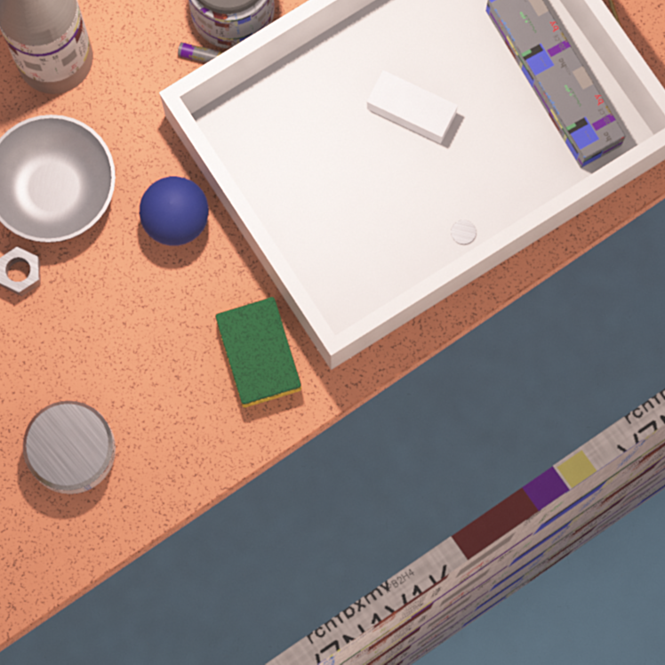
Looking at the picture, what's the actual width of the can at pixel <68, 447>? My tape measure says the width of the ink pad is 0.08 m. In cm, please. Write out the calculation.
Distance ≈ 217.7 cm
Edge pixels: (36, 414), (101, 479)
Size in pixels = √((101 − 36)² + (479 − 414)²) = 92 px
Focal length ≈ 2330 px
True size = distance × size in pixels ÷ focal length = 217.7 × 92 ÷ 2330 = 8.6 cm
